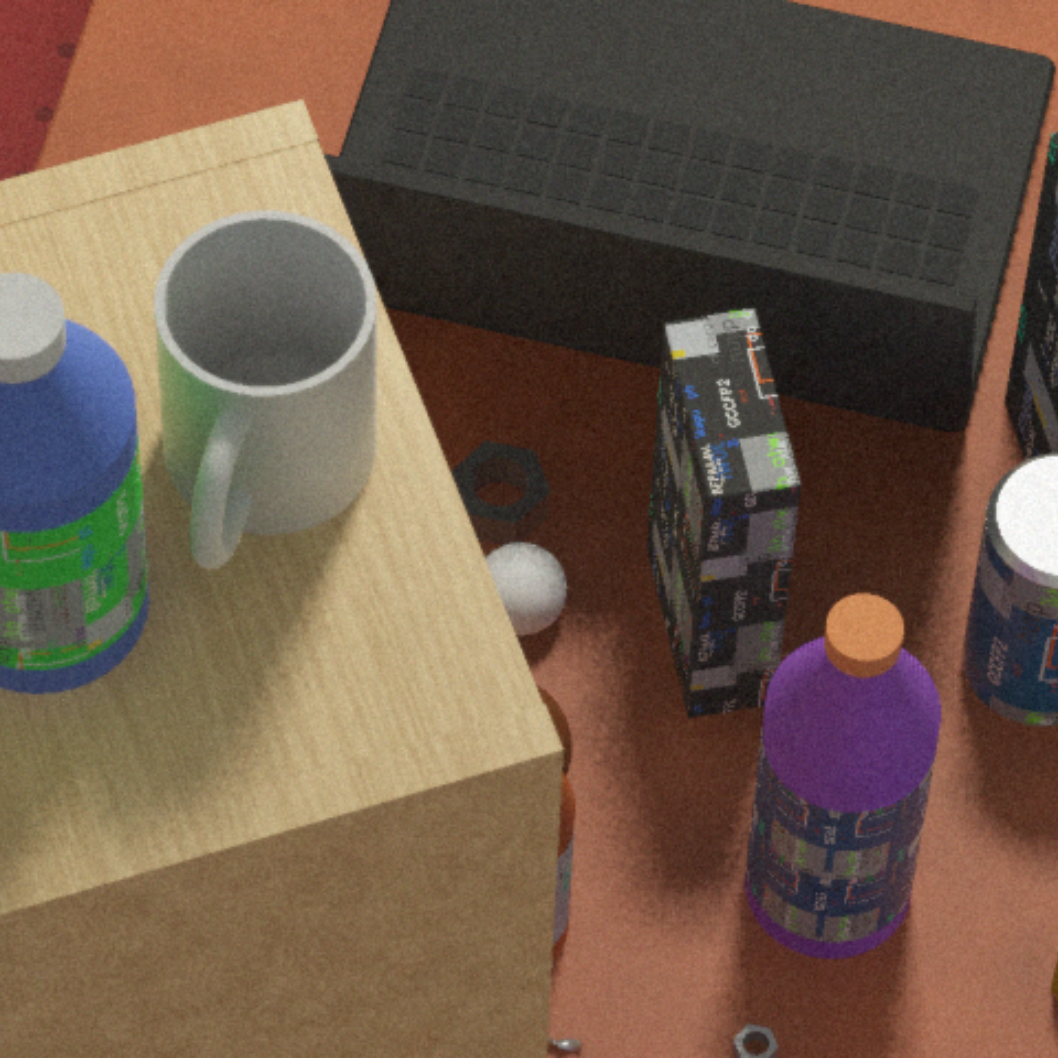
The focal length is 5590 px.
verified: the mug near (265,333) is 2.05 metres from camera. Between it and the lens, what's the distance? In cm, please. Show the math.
Distance = 205.0 cm, as given
No estimate is needed, so the answer is 205.0 cm.
